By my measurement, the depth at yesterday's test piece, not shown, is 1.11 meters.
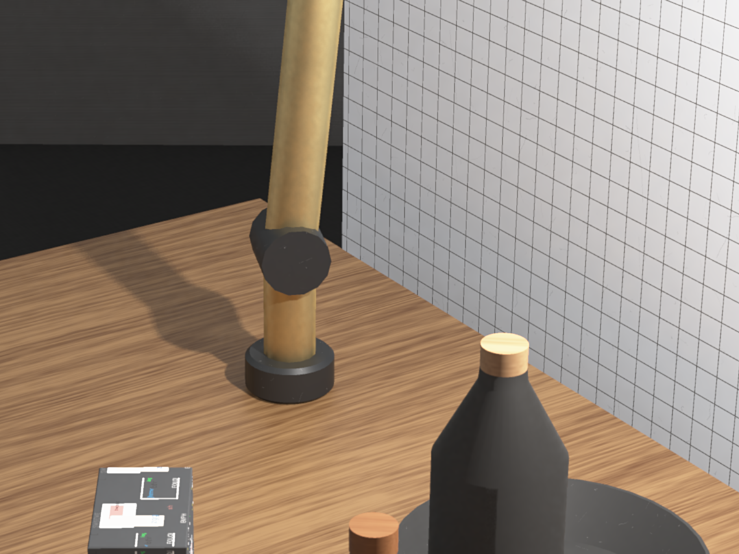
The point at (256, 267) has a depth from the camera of 2.3 meters.
